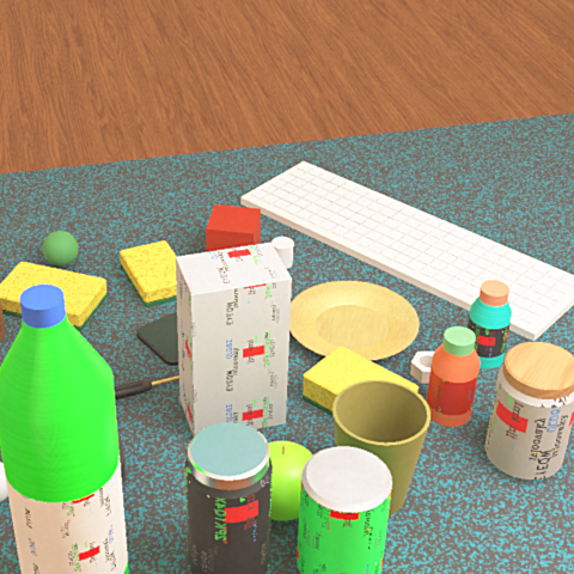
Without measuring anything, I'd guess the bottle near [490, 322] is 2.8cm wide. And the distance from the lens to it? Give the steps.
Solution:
Real span: about 4.0 cm
Edges: (469, 320), (508, 327)
Apparent span = sqrt((508 - 469)^2 + (327 - 320)^2) = 40 px
Focal length: about 1090 px
Distance from the camera = focal length * real span / apparent span = 1090 * 4.0 / 40 = 109.0 cm
